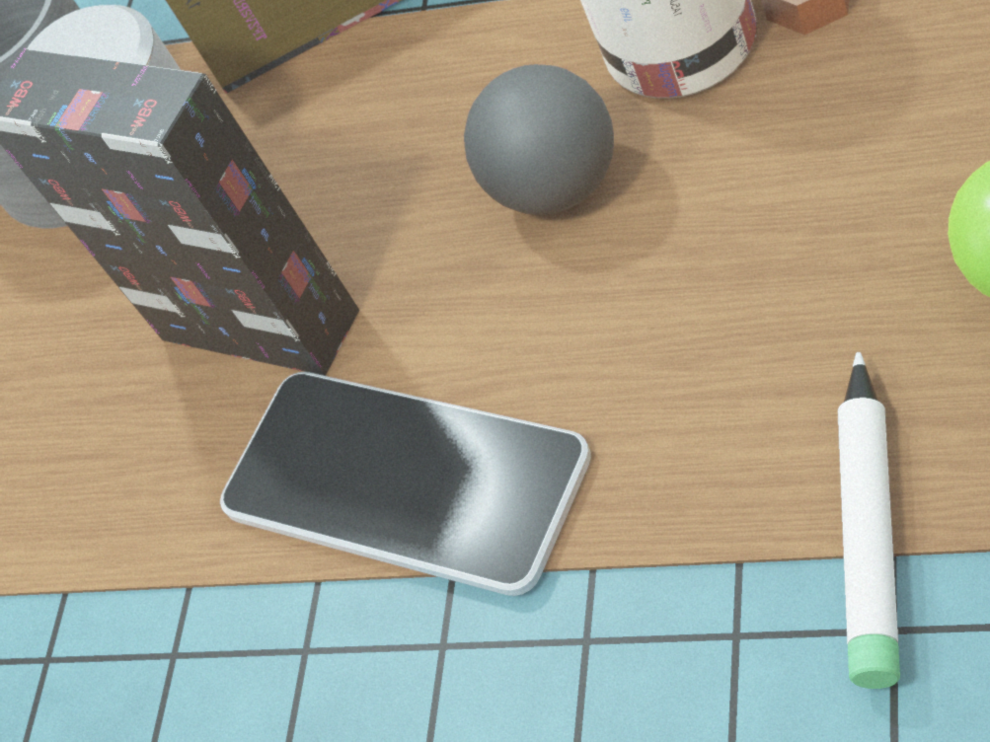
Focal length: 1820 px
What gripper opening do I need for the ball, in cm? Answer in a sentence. My estimate is 6.5 cm.
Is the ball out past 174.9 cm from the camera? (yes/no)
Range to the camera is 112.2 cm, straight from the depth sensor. No
